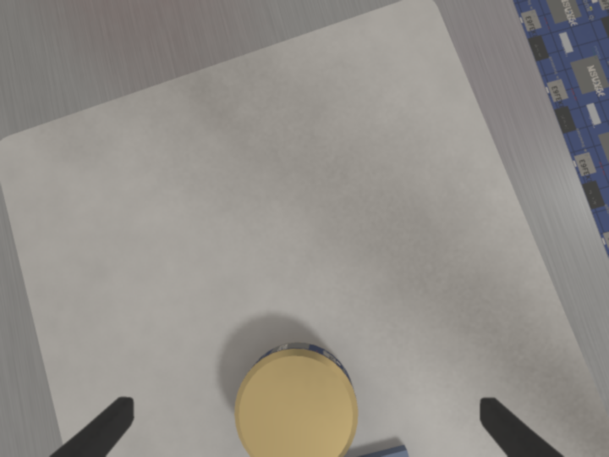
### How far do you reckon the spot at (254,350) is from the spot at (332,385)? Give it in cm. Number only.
7.1

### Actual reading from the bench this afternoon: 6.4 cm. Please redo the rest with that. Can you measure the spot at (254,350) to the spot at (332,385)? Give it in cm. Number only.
6.4

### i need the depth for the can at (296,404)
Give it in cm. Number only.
23.9

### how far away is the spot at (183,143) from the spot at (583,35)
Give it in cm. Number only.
105.7

